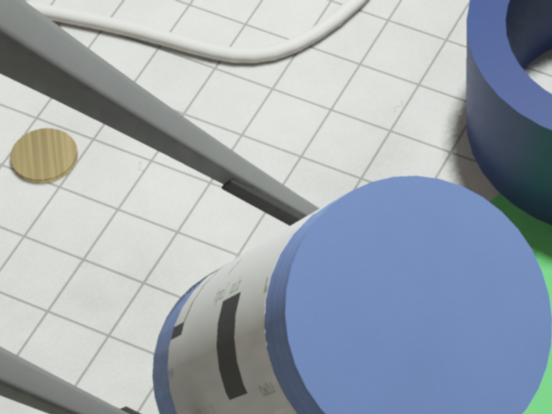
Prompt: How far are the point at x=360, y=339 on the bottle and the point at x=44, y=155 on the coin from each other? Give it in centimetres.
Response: The point at x=360, y=339 on the bottle and the point at x=44, y=155 on the coin are 26.6 cm apart.

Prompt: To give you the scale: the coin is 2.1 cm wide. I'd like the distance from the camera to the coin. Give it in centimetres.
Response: The distance from the camera to the coin is 64 cm.

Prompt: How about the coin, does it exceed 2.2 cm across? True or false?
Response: False

